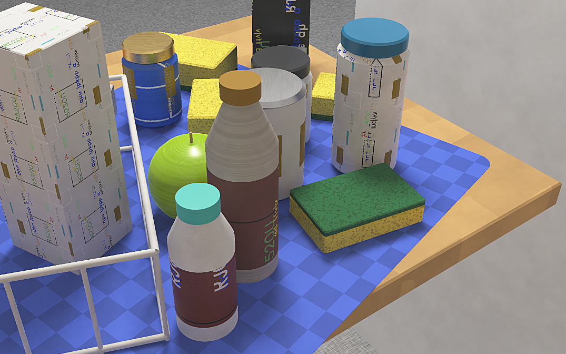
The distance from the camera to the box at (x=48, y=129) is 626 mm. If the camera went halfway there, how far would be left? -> 313 mm
